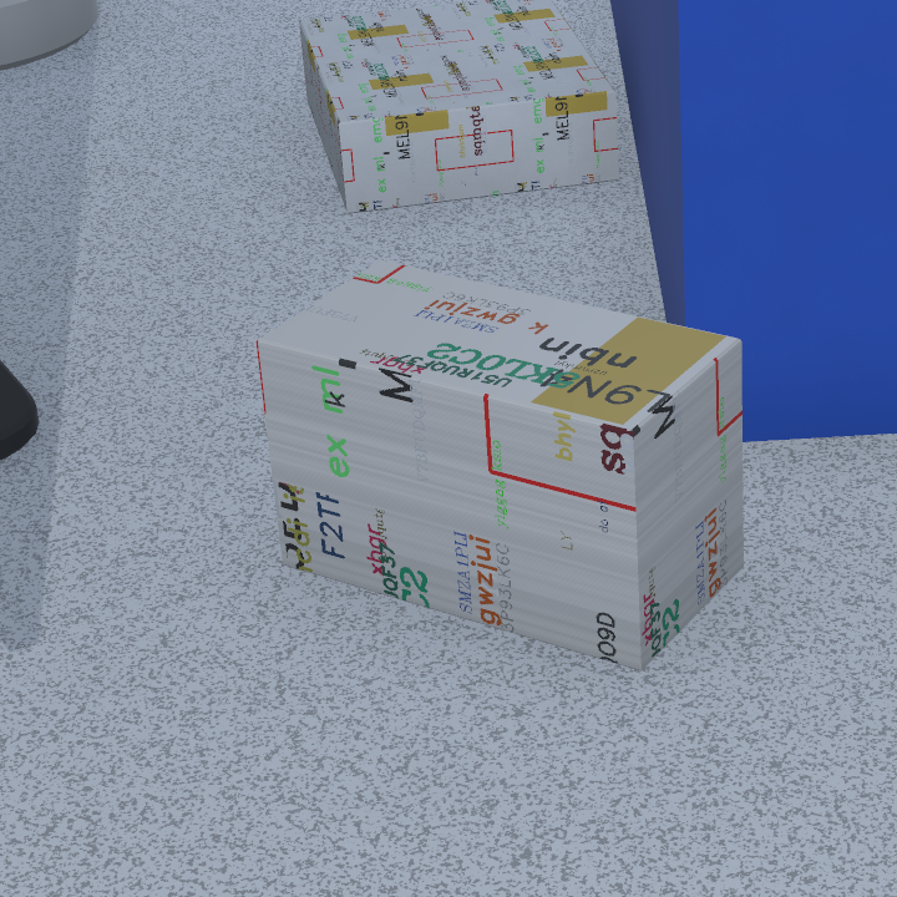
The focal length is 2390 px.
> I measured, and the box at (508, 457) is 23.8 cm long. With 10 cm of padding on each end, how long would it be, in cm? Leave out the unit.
43.8
